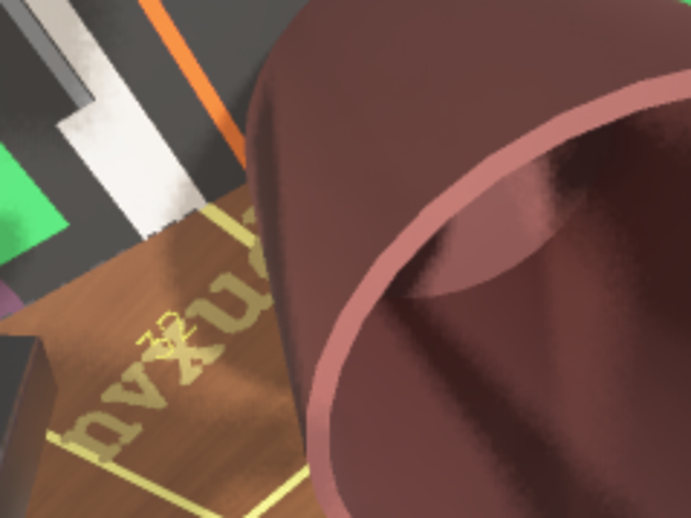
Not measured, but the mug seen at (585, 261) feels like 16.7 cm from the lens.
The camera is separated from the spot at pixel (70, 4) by 14.2 cm.
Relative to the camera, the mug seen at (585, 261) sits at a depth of 17.9 cm.
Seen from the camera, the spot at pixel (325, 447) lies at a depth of 9.3 cm.
